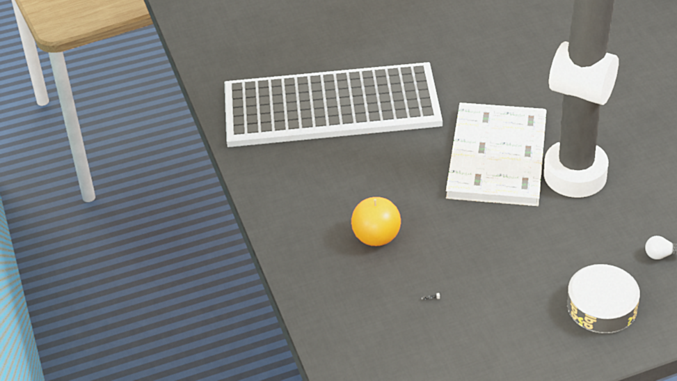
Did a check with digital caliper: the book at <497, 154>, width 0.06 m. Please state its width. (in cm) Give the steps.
Real size = 6.0 cm (from the question)
Answer: 6.0 cm
